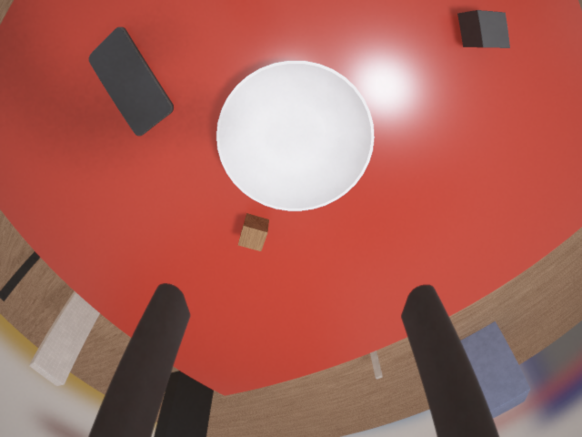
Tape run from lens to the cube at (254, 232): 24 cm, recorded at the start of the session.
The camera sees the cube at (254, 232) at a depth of 24 cm.
